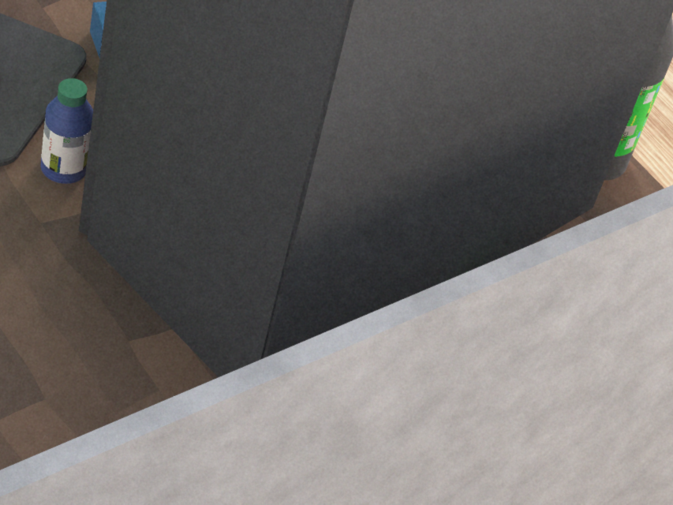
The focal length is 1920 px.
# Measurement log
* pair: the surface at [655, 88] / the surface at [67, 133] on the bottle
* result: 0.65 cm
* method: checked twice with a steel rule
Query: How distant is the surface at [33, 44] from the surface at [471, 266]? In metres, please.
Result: 0.57 m
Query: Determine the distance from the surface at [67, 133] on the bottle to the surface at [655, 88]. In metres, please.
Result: It looks closer to 0.65 m, so I'd double-check that 0.65 cm.
